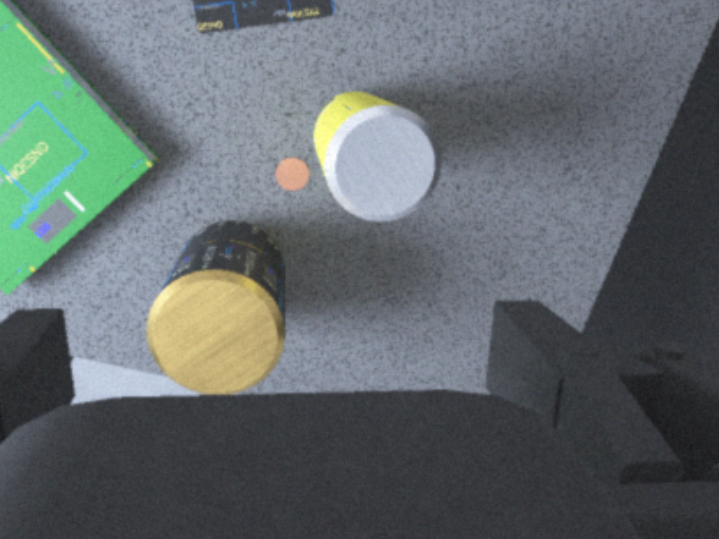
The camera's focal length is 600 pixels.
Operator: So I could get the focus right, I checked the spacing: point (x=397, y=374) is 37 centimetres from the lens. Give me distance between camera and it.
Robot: Depth: 37 centimetres.
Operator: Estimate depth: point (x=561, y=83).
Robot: The camera is 32.3 centimetres from point (x=561, y=83).
